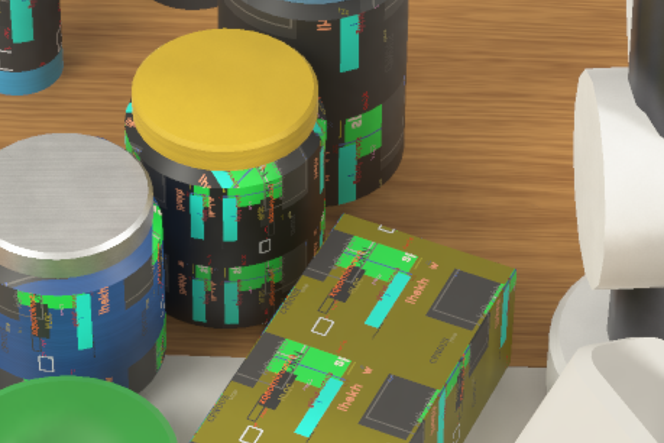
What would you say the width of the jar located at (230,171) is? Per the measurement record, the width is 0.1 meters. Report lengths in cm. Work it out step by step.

True size = 10.0 cm, as given
Answer: 10.0 cm
